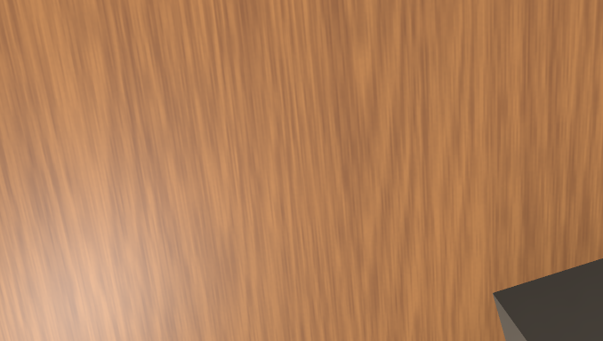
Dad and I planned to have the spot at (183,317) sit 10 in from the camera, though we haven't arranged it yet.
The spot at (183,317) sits 5 in from the camera.
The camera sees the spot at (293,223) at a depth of 5 in.
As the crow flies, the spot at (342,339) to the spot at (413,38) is 3 in.
